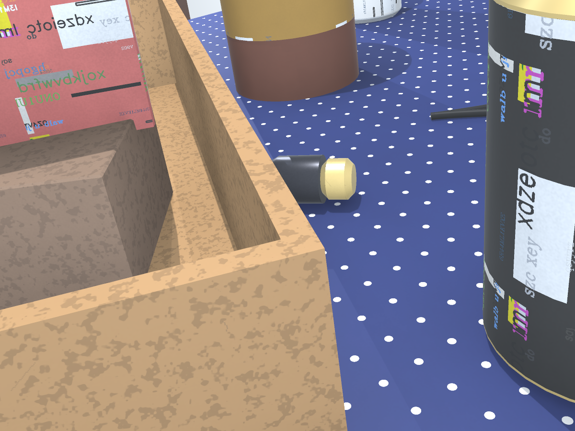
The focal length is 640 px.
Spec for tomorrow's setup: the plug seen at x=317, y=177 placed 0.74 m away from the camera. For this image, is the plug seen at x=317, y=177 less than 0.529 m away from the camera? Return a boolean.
true
